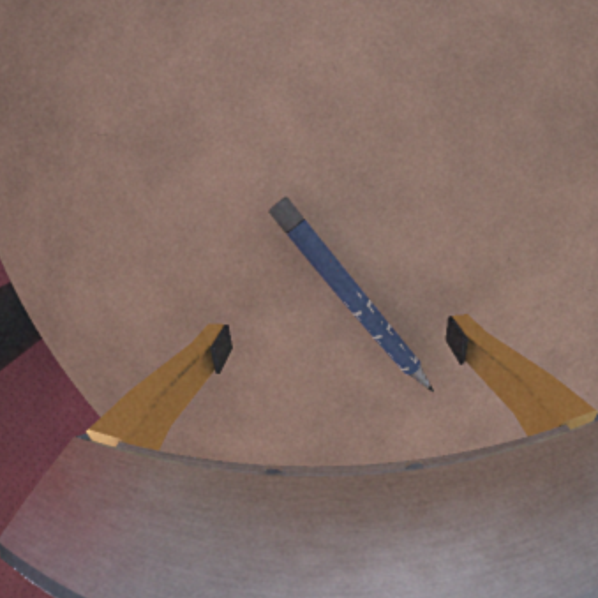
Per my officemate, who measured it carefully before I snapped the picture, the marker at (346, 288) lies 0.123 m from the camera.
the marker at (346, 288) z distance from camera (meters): 0.123
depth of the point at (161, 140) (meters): 0.116
